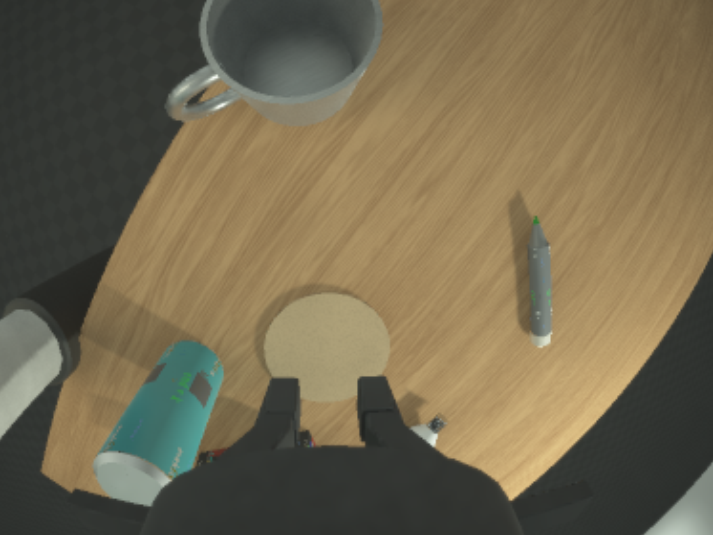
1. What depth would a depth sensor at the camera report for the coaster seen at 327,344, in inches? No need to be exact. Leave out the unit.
11
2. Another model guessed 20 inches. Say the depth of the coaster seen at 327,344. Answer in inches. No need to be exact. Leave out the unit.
11
